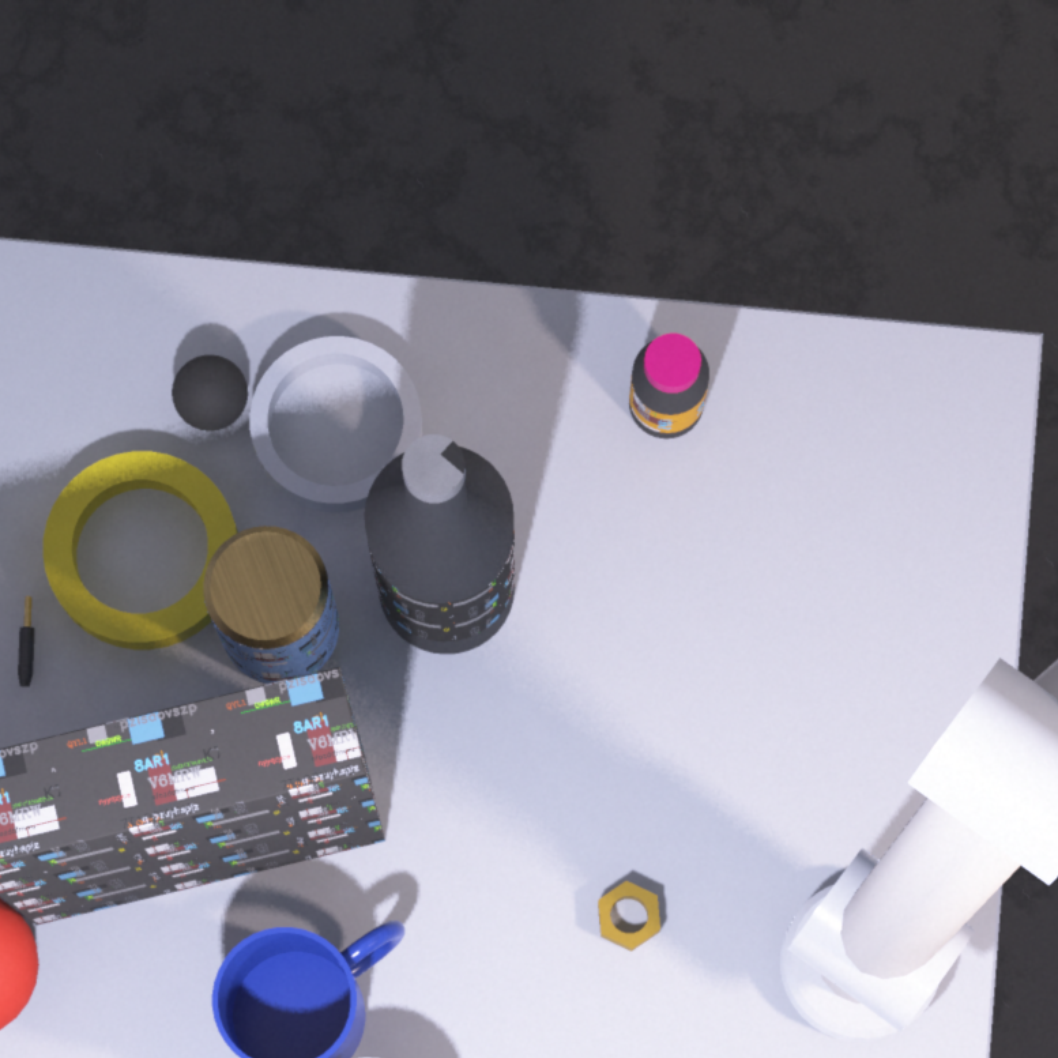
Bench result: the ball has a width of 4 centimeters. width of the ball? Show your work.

Real size = 4.0 cm (given)
So the width is 4.0 cm.
